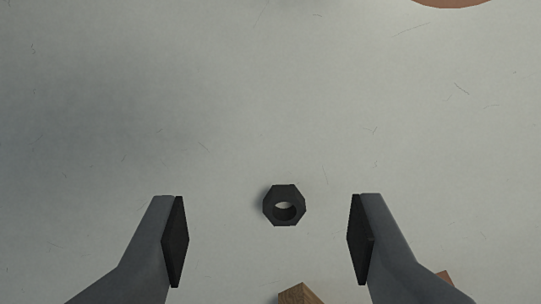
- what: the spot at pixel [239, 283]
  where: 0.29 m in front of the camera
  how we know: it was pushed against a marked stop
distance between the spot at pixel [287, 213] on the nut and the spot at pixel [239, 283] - 0.086 m.
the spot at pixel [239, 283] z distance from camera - 0.29 m.
